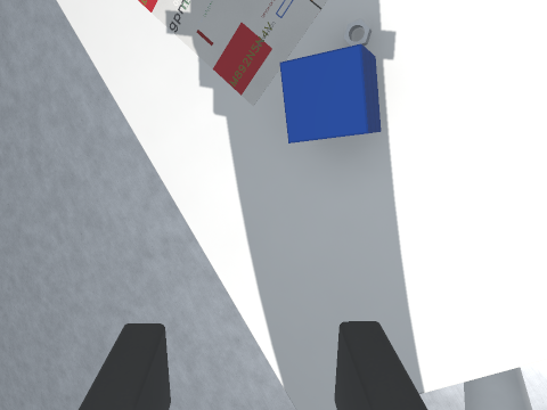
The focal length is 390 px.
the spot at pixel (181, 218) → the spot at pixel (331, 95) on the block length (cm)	116
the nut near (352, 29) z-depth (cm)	22
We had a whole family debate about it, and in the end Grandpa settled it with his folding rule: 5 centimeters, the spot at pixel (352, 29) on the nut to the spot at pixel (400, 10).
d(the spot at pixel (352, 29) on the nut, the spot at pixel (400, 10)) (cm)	5
